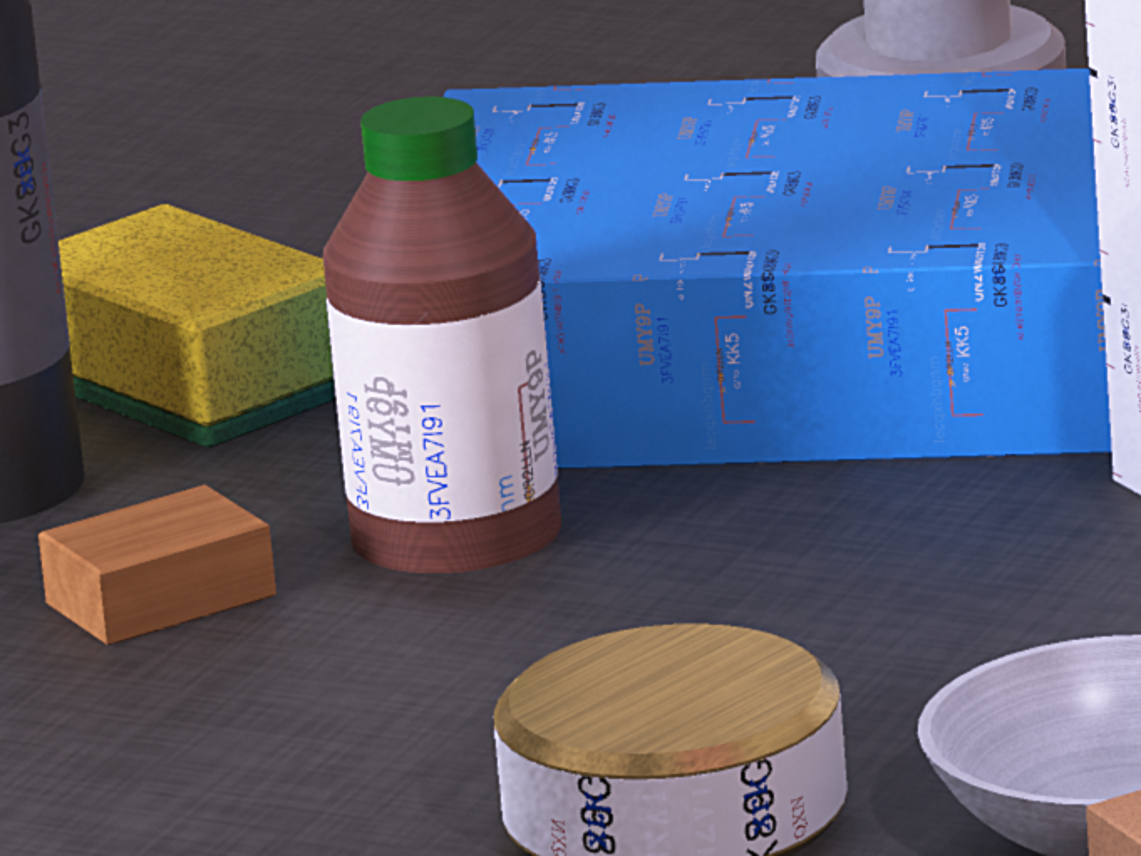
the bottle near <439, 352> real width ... 0.06 meters
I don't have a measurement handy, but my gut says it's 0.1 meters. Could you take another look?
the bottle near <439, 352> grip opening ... 0.06 meters
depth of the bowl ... 1.82 meters
